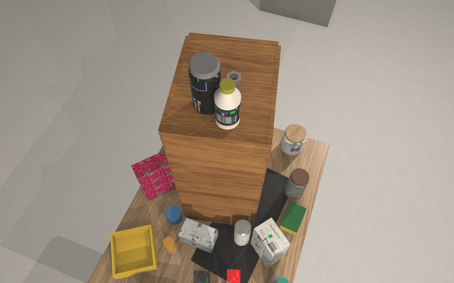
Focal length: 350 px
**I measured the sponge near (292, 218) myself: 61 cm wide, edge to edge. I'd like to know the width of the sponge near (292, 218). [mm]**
I think there's been a mix-up: it looks like 61 mm, not 61 cm.

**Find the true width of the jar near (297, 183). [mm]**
Around 63 mm across.

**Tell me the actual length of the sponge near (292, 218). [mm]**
My estimate is 102 mm.

